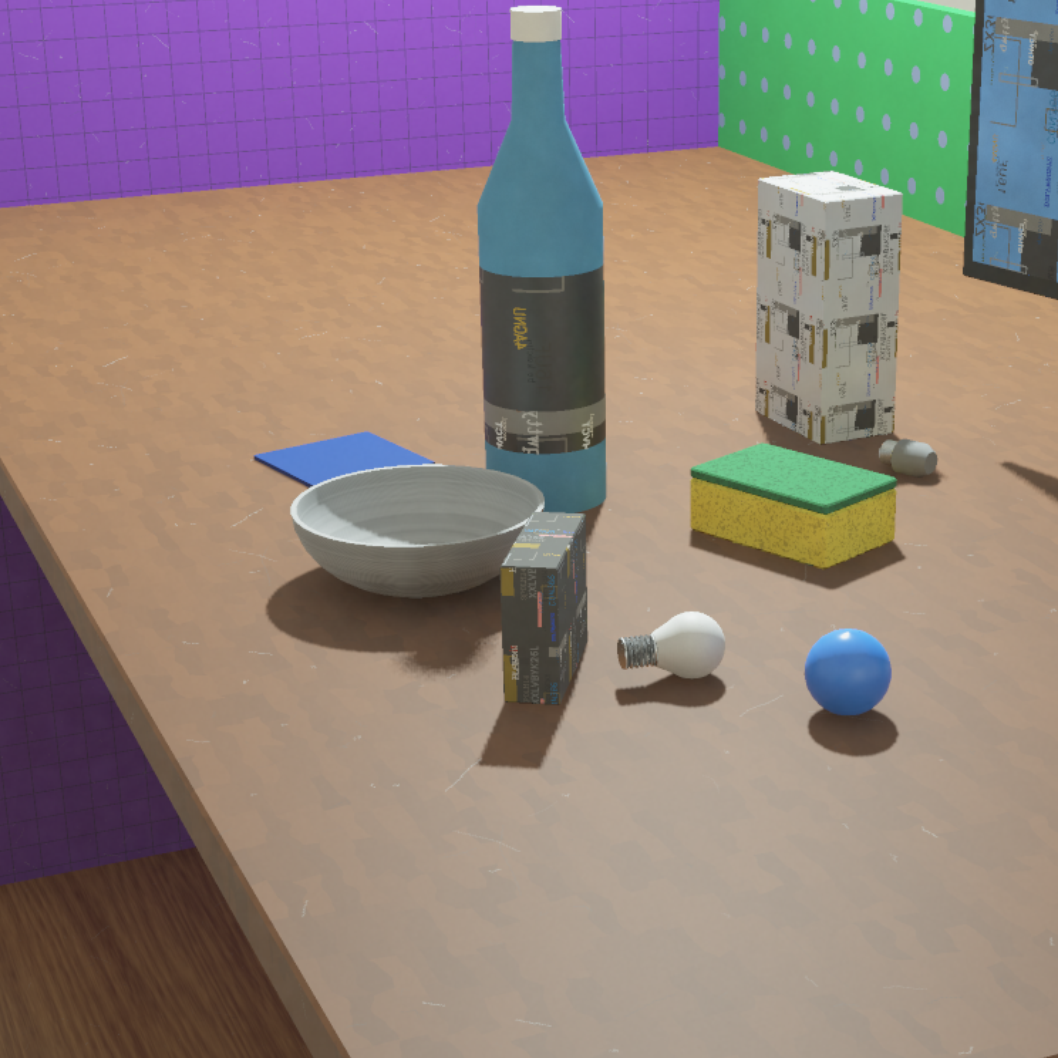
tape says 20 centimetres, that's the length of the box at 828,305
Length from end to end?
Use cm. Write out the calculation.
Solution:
Real span = 20.0 cm (given)
No estimate is needed, so the answer is 20.0 cm.
